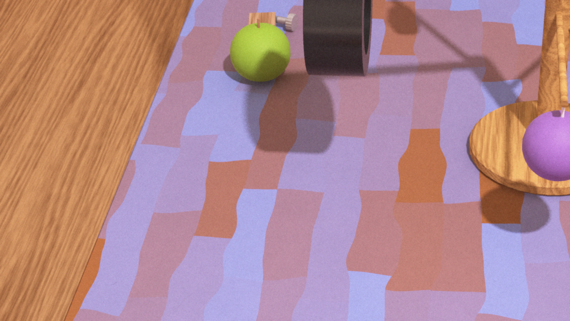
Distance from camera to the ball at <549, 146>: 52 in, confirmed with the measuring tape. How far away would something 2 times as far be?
That would be 104 in.
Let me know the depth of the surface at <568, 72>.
Depth: 68.9 in.
